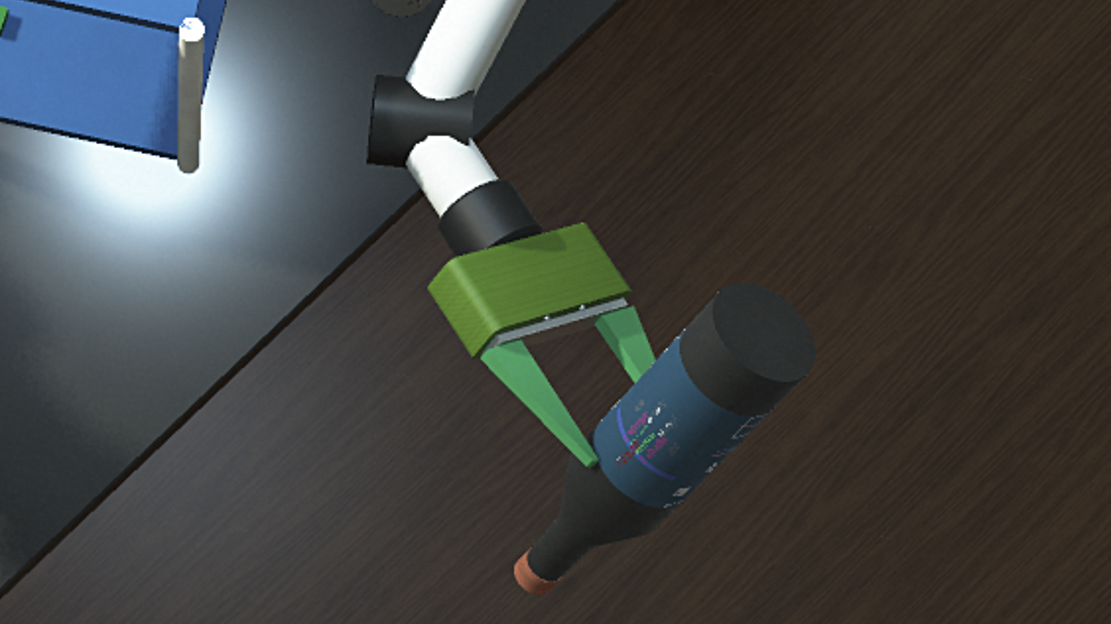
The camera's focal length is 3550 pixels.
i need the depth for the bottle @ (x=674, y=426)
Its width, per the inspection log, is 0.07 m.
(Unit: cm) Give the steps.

Real span = 7.0 cm (given)
Endpoints: (614, 405), (696, 485)
Span in pixels = sqrt((696 - 614)**2 + (485 - 405)**2) = 115 px
Depth = focal length * real span / span in pixels = 3550 * 7.0 / 115 = 216.1 cm
